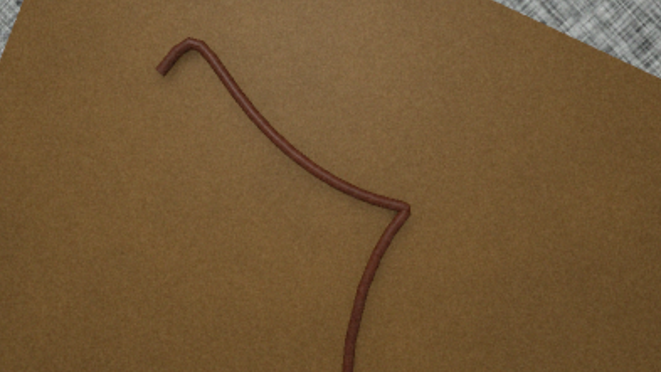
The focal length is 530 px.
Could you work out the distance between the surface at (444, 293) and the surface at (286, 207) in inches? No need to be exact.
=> about 4 inches
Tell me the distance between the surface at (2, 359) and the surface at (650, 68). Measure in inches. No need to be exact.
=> about 16 inches
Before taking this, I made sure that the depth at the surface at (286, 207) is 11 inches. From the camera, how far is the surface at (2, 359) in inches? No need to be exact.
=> about 12 inches
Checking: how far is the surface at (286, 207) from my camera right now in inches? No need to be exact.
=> 11 inches
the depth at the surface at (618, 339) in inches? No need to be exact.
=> about 10 inches
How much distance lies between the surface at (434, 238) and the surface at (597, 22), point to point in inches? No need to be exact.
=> about 5 inches
